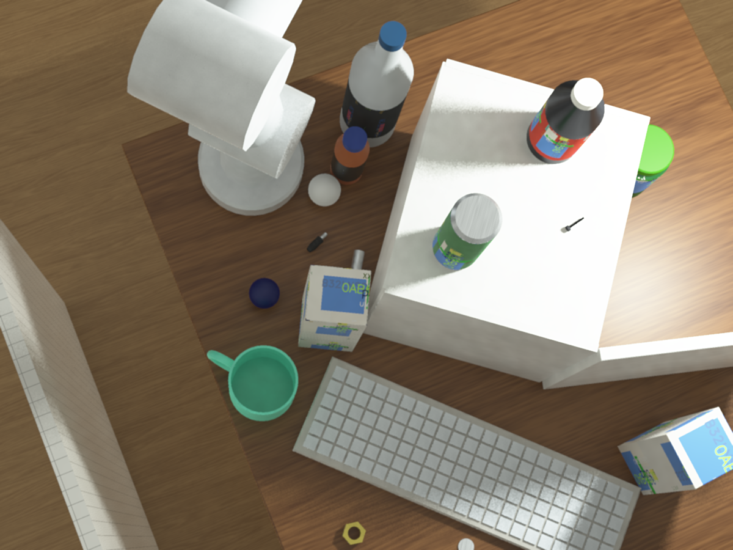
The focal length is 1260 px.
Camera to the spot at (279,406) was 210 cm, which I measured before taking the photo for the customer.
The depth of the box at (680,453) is 189 cm.
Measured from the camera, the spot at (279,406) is 210 cm away.
